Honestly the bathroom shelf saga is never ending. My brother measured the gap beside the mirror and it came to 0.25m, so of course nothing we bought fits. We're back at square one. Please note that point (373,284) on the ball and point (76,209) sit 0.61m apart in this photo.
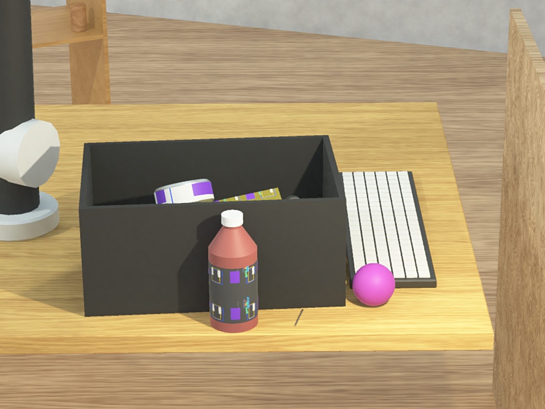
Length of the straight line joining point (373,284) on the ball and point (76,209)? 0.61m
